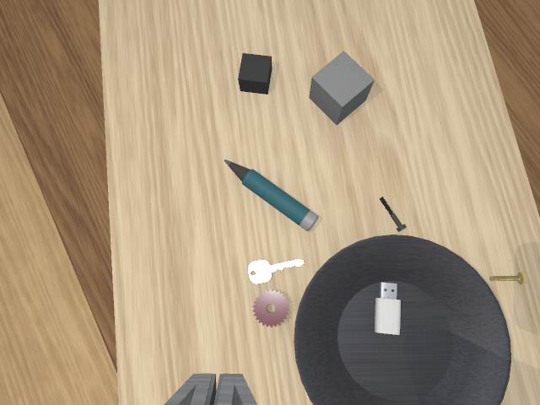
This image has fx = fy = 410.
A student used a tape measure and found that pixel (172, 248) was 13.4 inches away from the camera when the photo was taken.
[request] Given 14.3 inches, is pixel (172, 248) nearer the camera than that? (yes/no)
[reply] Yes
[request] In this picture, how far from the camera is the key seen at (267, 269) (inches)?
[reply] 13 inches
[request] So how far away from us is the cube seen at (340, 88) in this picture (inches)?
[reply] 13 inches
